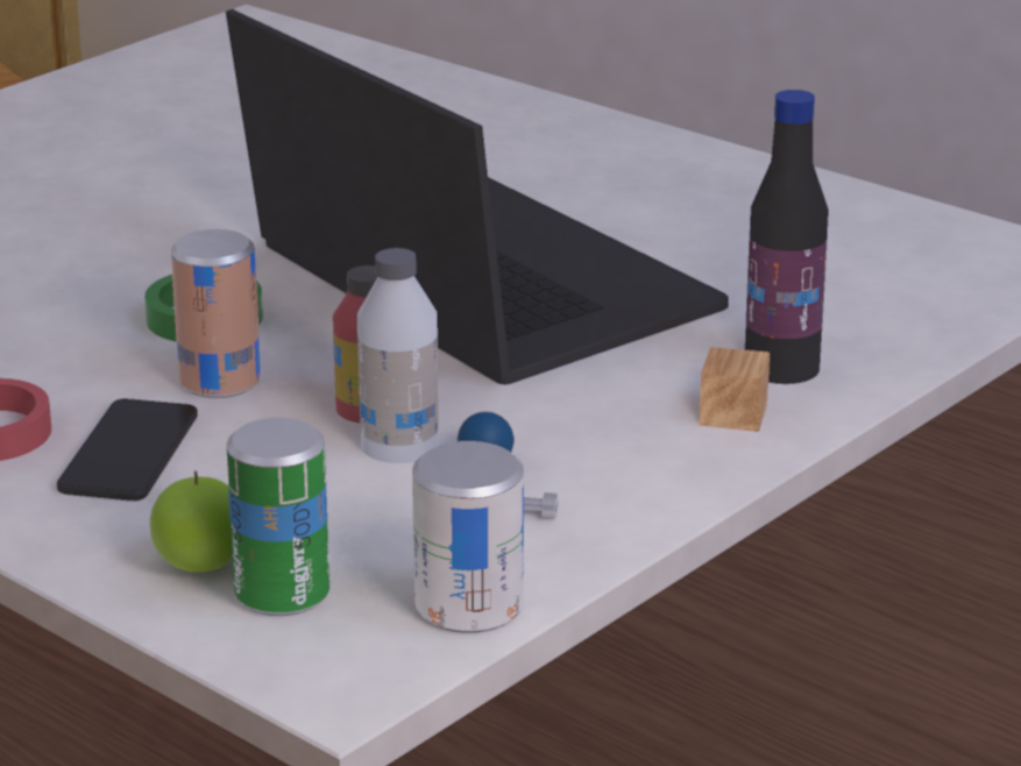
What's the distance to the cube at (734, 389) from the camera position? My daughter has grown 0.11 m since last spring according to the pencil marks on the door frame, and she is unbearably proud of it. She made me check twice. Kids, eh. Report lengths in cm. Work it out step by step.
Actual size ~ 5.0 cm
Edges: (701, 386), (767, 392)
Size in the image = sqrt((767 - 701)**2 + (392 - 386)**2) = 66 px
Focal length ~ 2540 px
Depth = focal length * actual size / size in the image = 2540 * 5.0 / 66 = 192.4 cm
